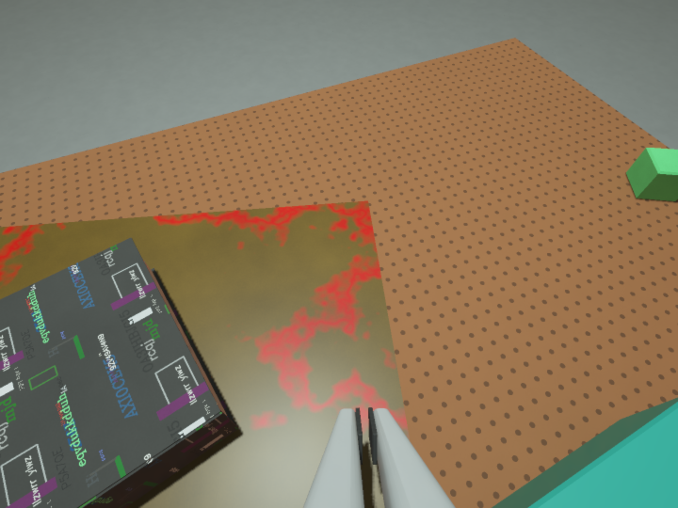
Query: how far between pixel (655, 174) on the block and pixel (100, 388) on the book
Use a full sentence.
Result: In the real scene, pixel (655, 174) on the block and pixel (100, 388) on the book are separated by 375 mm, point to point.
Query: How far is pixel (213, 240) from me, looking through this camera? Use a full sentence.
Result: Pixel (213, 240) has a depth from the camera of 280 mm.
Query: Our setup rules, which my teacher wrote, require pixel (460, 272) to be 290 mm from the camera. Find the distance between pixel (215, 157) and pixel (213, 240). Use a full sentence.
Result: Measured in 3D, the distance from pixel (215, 157) to pixel (213, 240) is 91 mm.
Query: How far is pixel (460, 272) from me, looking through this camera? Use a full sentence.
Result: Pixel (460, 272) sits 265 mm from the camera.
